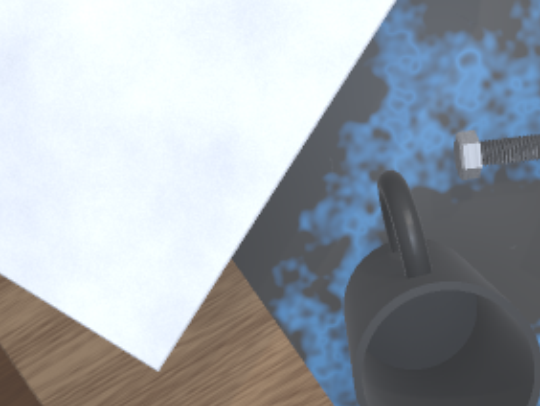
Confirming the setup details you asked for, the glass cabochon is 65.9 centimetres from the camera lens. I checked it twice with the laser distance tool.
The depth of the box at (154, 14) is 27.5 centimetres.
